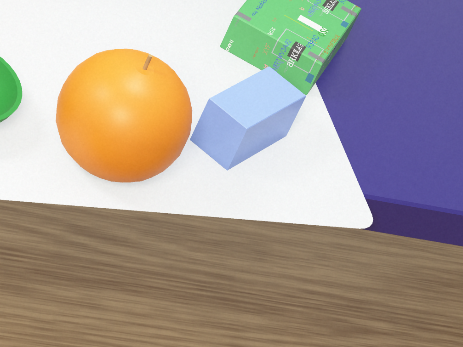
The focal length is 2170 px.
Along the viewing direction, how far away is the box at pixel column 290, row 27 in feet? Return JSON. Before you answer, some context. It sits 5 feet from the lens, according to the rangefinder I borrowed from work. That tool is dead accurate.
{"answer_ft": 5}
